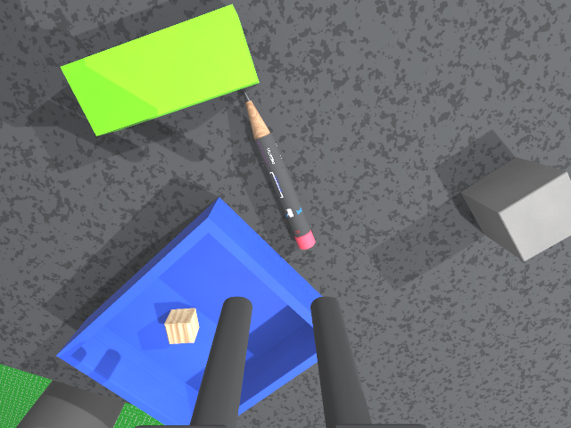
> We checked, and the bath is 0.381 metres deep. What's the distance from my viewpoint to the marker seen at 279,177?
0.227 metres
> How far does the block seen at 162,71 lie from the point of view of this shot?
0.187 metres
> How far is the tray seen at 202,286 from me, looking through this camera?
0.272 metres
